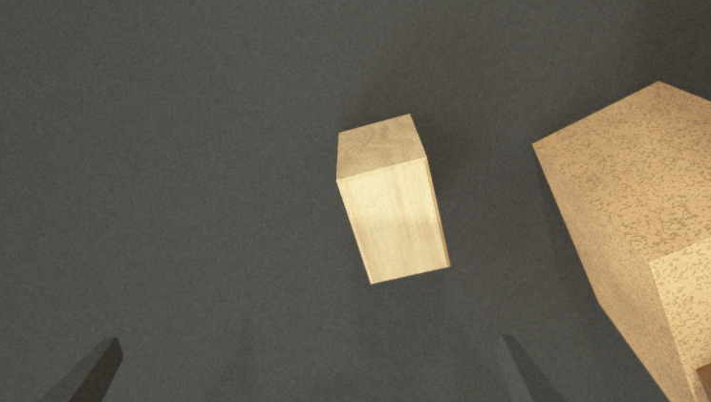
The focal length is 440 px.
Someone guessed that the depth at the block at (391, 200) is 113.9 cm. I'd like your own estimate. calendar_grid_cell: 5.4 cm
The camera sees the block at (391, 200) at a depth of 17.1 cm.
